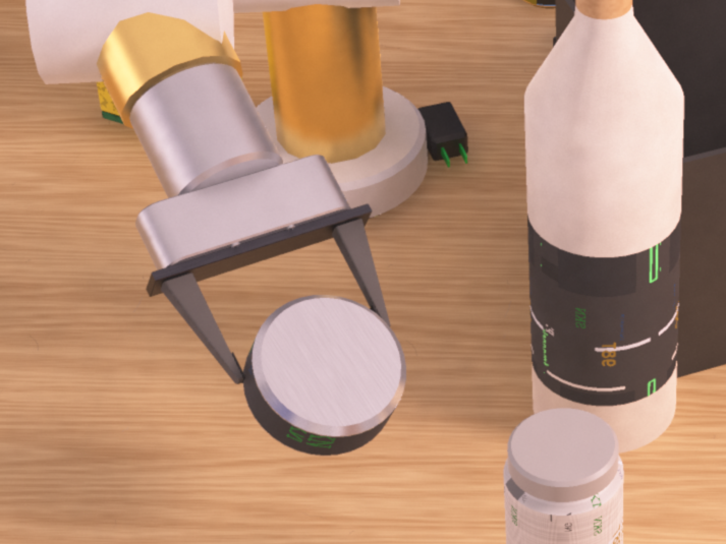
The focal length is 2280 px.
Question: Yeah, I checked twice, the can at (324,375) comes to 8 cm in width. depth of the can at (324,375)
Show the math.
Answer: Physical size = 8.0 cm, as given
Edge pixels: (254, 340), (393, 410)
Size in pixels = sqrt((393 - 254)^2 + (410 - 340)^2) = 156 px
Distance from the camera = focal length * physical size / size in pixels = 2280 * 8.0 / 156 = 116.9 cm
